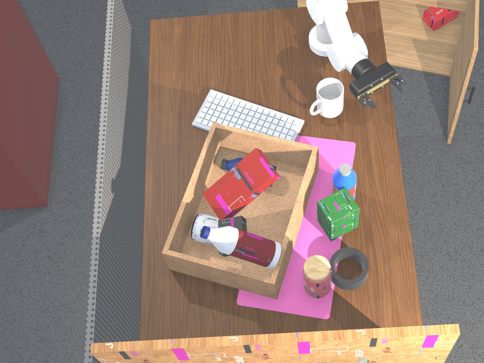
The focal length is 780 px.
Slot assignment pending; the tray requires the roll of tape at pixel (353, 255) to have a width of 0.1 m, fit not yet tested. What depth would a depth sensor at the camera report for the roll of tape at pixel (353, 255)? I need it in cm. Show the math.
Real span ≈ 9.3 cm
Edges: (331, 268), (368, 268)
Apparent span = 368 − 331 = 37 px
Depth = focal length × real span / apparent span = 780 × 9.3 / 37 = 196.1 cm
